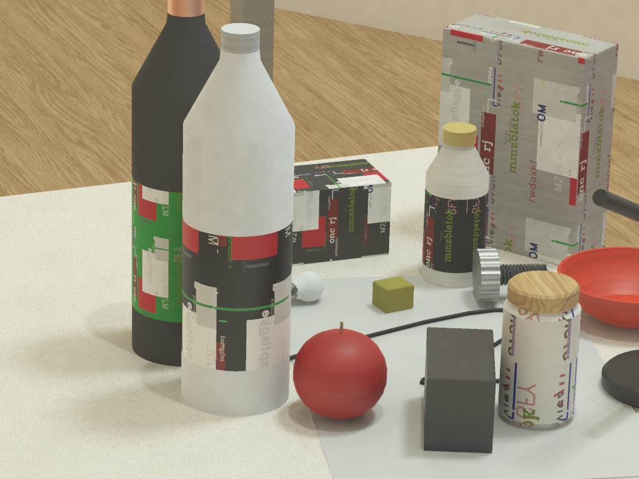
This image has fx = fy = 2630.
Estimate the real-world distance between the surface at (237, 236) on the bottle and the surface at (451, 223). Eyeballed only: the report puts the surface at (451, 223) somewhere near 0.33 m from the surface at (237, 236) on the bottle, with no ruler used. About 0.35 m
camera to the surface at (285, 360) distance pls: About 2.12 m
